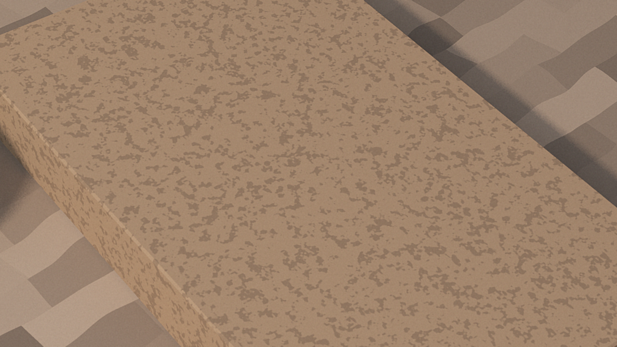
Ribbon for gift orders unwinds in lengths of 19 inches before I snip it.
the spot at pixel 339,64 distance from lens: 20.9 inches
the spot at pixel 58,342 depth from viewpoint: 18.4 inches
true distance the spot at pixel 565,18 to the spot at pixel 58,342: 10.2 inches
